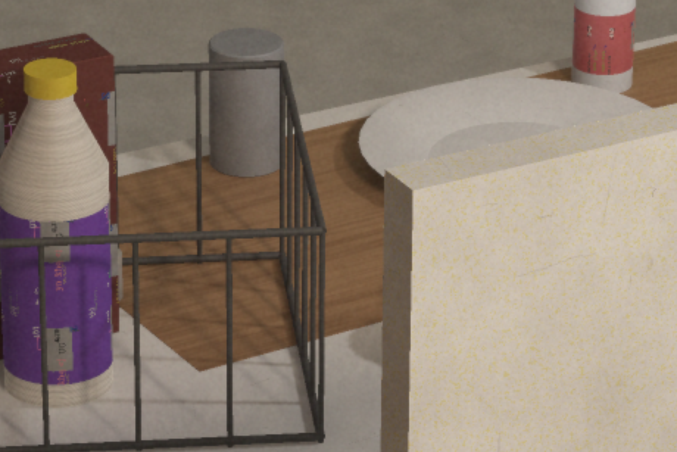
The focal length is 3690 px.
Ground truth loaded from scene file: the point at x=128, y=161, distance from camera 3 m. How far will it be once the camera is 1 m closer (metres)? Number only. 2
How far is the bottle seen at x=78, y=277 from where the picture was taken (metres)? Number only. 2.6
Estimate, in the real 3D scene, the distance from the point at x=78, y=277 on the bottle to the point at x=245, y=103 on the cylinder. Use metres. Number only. 0.4
